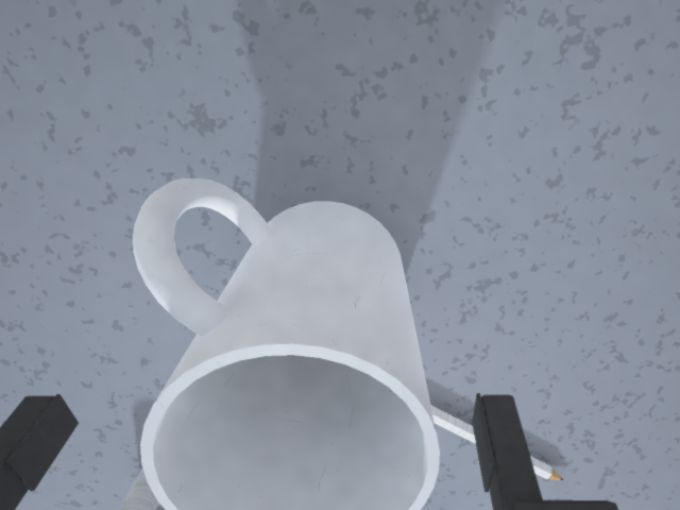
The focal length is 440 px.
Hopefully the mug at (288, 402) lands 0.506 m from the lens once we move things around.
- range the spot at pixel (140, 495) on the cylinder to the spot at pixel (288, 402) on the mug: 0.134 m
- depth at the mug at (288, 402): 0.185 m
